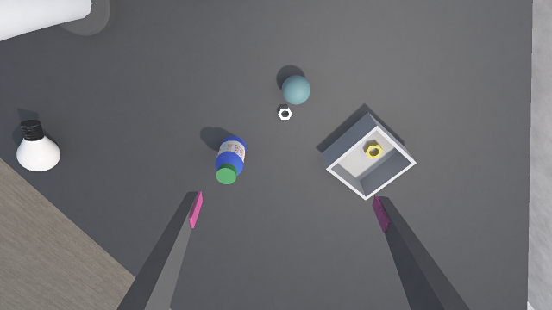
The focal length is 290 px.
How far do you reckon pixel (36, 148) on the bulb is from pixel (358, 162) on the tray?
I'd say 532 millimeters.
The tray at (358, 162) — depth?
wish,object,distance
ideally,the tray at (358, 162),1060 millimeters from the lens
I'd say 517 millimeters.
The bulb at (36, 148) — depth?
Somewhere near 456 millimeters.
